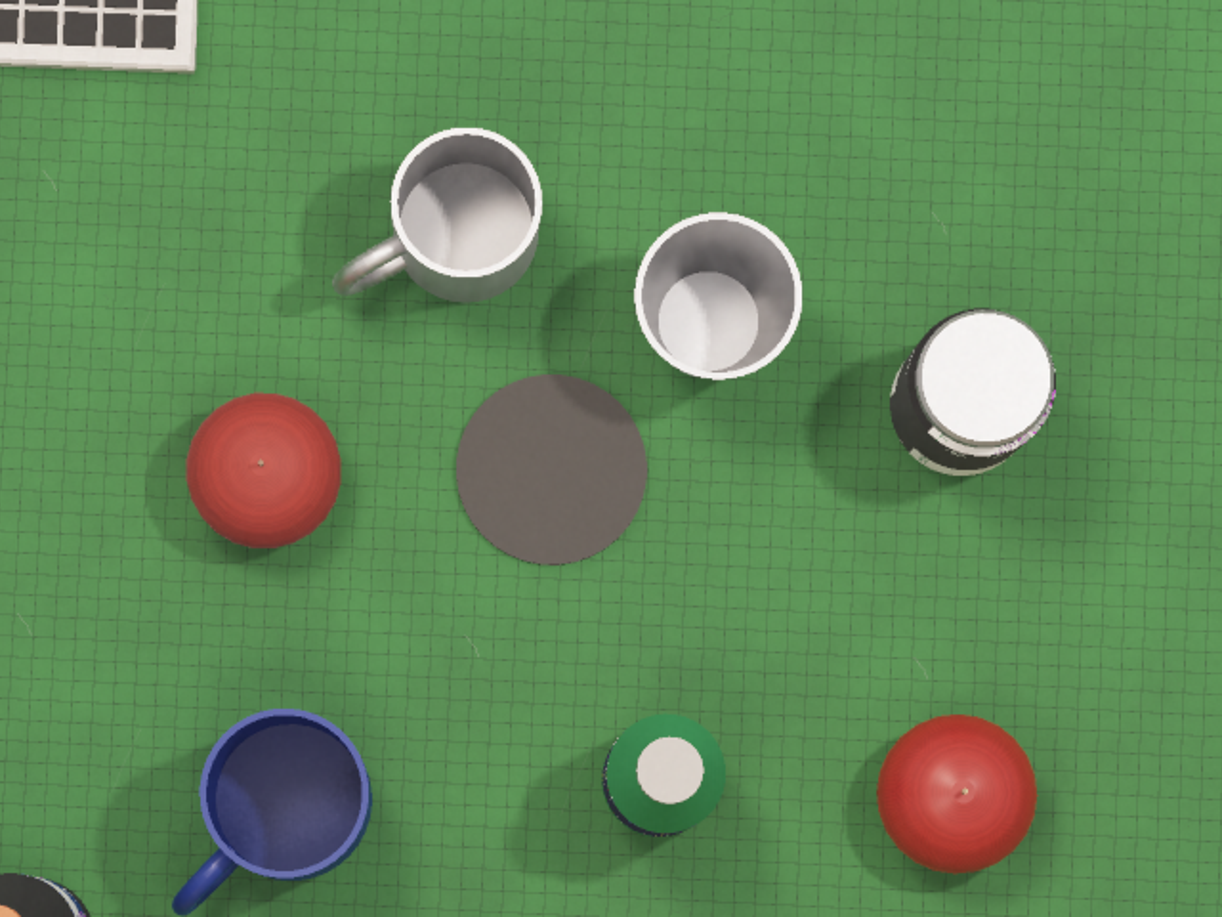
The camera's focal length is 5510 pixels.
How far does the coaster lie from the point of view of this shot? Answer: 2.64 m
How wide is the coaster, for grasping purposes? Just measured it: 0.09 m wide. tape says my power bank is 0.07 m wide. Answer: 0.09 m
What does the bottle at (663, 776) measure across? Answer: 0.06 m
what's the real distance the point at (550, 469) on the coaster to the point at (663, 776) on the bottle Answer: 0.21 m
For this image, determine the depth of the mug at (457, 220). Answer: 2.63 m
